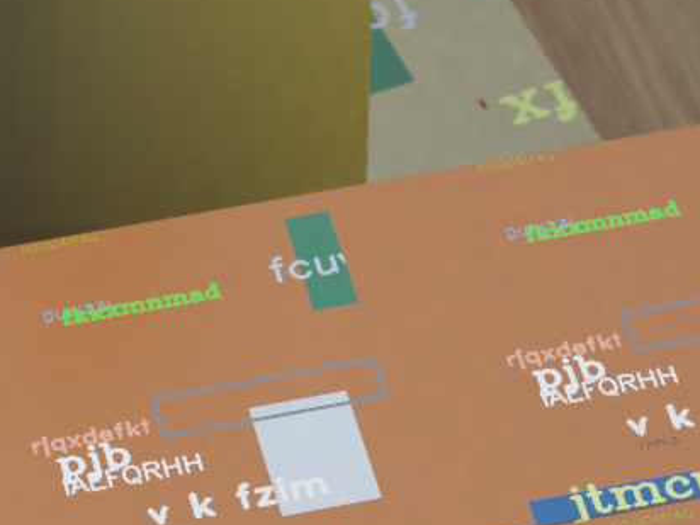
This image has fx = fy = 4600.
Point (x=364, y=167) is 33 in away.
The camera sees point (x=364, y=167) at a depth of 33 in.
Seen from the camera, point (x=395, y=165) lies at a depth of 40.6 in.
